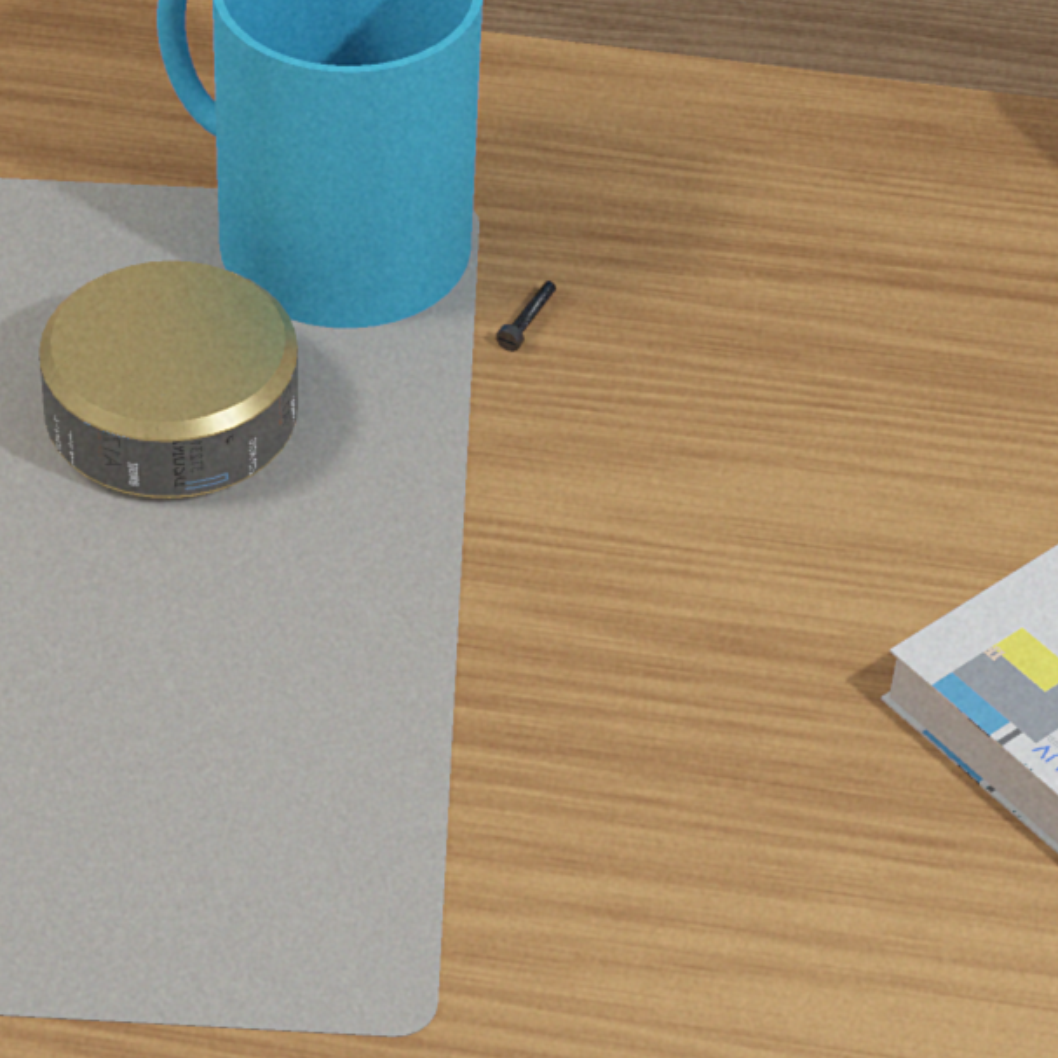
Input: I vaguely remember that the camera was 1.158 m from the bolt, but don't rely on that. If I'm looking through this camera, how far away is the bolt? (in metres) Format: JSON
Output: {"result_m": 1.154}
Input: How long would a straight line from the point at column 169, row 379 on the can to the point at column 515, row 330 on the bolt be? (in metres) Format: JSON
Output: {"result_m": 0.129}
